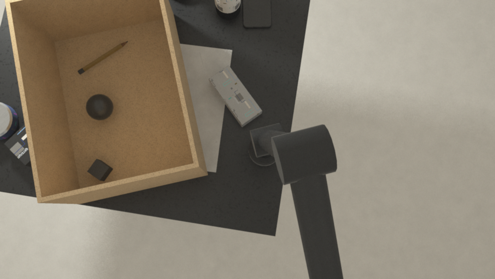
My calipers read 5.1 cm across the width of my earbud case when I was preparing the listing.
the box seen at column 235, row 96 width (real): 5.8 cm
